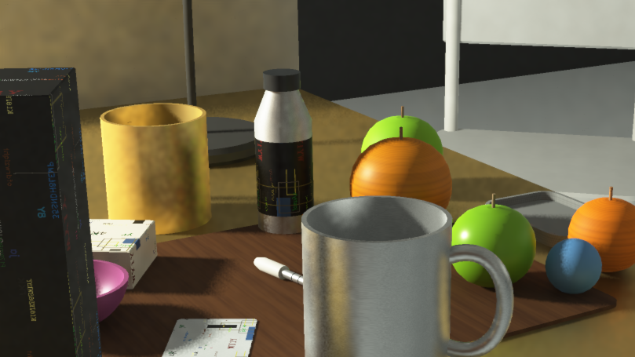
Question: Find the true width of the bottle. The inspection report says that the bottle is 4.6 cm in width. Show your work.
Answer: Physical span = 4.6 cm (your figure)
Answer: 4.6 cm
